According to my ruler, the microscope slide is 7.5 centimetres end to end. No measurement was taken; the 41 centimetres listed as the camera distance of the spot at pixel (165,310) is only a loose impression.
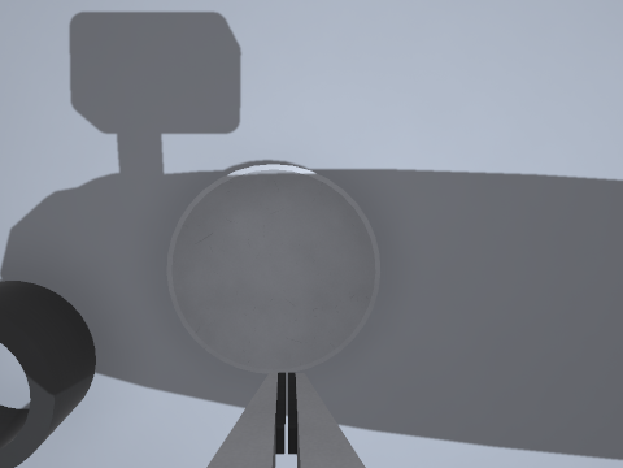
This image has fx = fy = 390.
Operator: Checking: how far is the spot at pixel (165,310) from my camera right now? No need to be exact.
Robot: 25 centimetres
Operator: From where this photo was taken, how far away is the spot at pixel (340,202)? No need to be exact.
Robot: 23 centimetres
